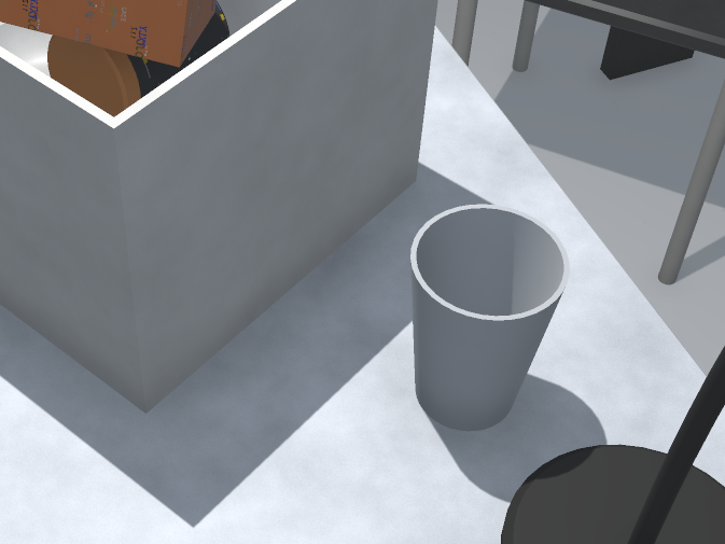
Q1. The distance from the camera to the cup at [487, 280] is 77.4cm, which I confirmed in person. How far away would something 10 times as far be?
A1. 774cm

